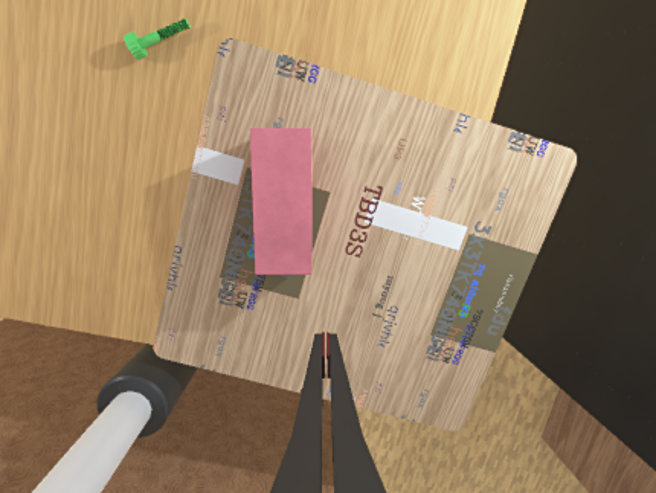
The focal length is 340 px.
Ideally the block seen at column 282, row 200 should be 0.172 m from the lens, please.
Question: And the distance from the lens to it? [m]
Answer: 0.335

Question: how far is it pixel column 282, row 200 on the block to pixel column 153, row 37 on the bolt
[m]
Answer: 0.217

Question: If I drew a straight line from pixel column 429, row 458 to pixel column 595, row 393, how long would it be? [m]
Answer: 1.118

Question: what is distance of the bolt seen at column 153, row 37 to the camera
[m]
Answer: 0.343

